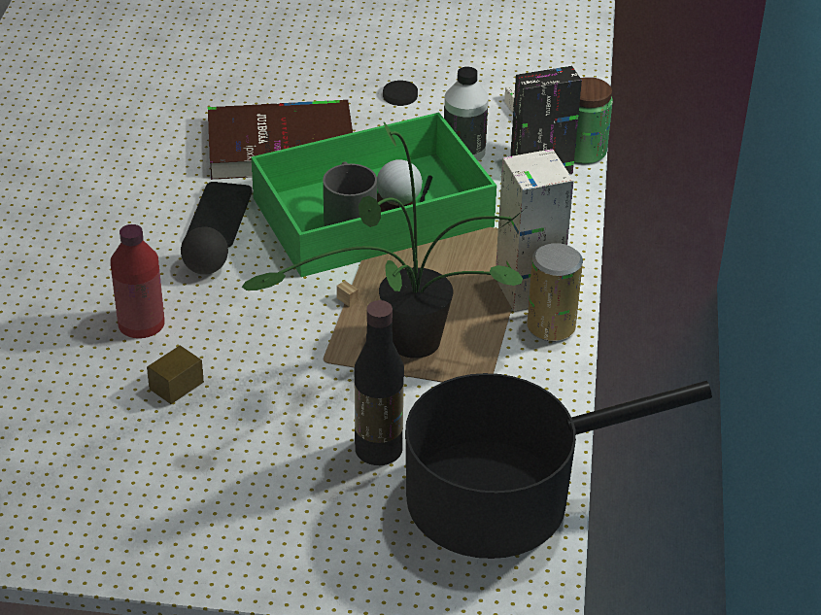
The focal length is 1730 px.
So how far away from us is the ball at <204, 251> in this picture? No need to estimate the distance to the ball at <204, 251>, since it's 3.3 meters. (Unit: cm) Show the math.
Depth: about 330.0 cm, as given
No estimate is needed, so the answer is 330.0 cm.
